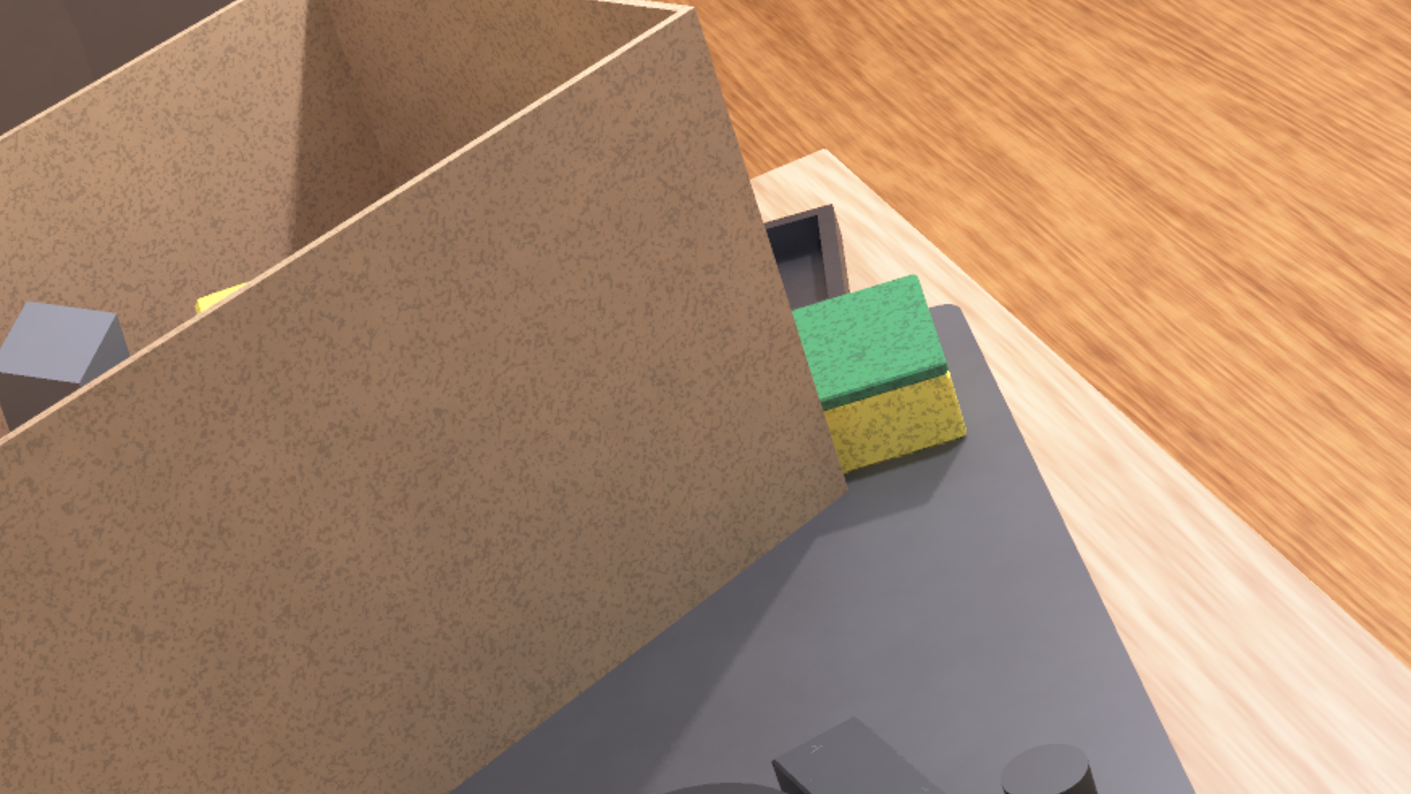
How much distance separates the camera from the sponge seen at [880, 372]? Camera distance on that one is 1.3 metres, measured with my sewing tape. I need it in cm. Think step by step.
Depth = 130.0 cm (from the question)
No estimate is needed, so the answer is 130.0 cm.
